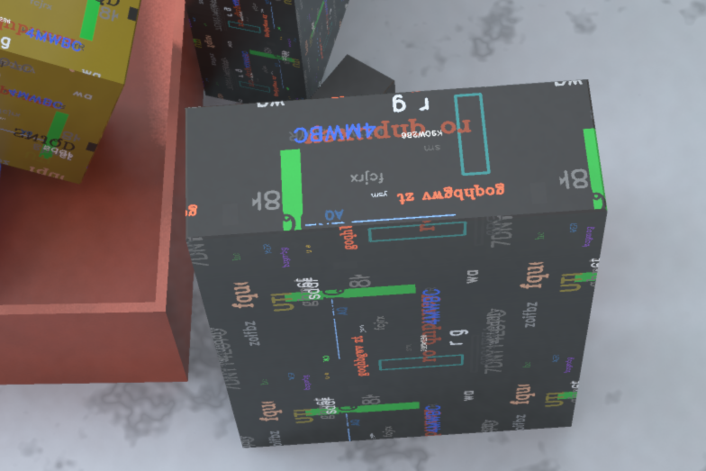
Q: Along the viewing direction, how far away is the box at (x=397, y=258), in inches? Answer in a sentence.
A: The z-distance from the camera to the box at (x=397, y=258) is 25.2 inches.
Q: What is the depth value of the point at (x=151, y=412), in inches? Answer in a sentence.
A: The depth at the point at (x=151, y=412) is 31.7 inches.
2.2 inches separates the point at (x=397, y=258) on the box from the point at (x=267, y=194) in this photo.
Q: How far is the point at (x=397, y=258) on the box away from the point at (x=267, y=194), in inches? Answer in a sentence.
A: Taking depth into account, the point at (x=397, y=258) on the box and the point at (x=267, y=194) are 2.2 inches apart.
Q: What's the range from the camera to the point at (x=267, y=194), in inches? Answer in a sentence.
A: The point at (x=267, y=194) has a depth from the camera of 24.8 inches.
